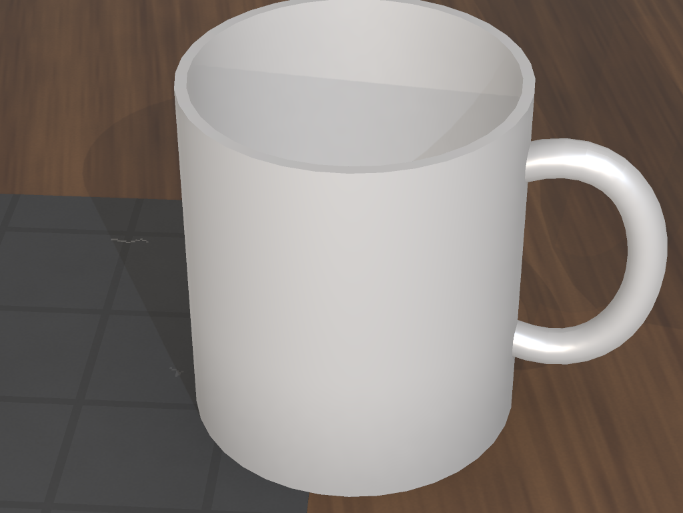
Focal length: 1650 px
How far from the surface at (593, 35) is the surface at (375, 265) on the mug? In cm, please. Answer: Looks like 27.9 centimetres.
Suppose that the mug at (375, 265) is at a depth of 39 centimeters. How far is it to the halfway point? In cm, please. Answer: That would be 19.5 centimetres.
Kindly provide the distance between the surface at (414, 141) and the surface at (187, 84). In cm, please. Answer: Straight line: 8.2 centimetres.
